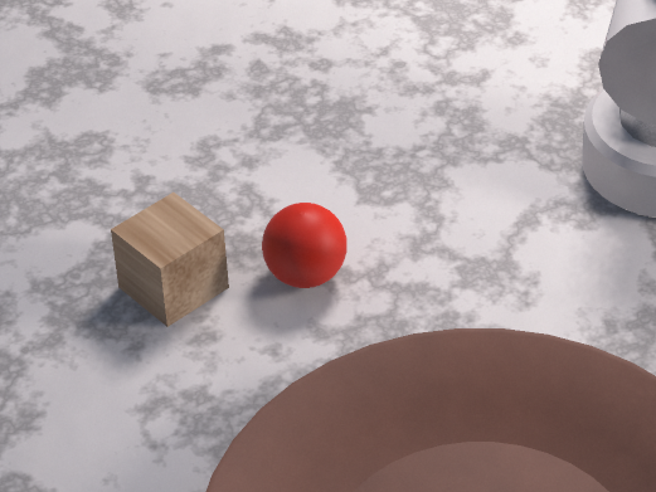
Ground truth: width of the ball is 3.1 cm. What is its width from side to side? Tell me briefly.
Using the given value, 3.1 cm.
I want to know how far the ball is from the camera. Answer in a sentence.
The camera is 72.6 cm from the ball.
